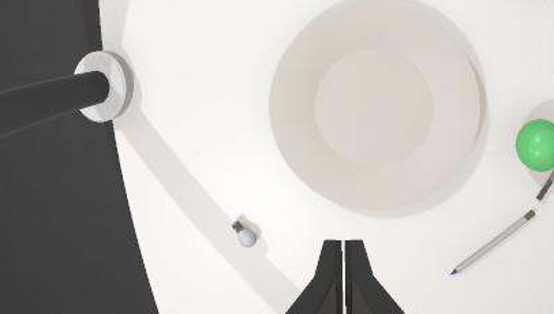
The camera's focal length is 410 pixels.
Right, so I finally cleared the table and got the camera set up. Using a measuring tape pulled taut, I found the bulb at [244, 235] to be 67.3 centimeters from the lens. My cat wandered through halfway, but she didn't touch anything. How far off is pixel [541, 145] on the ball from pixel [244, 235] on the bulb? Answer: roughly 48.1 centimeters
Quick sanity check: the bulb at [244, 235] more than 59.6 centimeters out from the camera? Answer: yes
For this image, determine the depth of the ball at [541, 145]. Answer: roughly 47 centimeters
